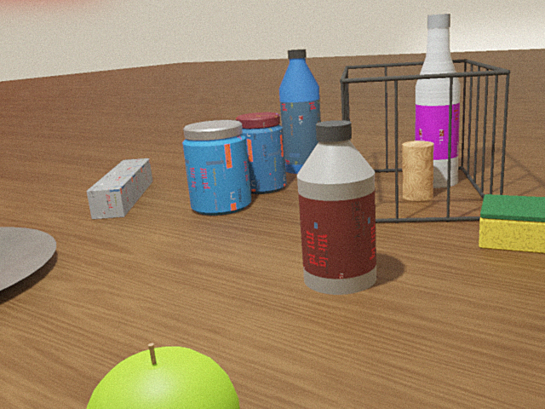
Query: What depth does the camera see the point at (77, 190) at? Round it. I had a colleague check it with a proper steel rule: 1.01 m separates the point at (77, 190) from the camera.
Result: 1.01 m.
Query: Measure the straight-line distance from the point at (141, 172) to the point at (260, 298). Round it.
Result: Roughly 0.49 m.
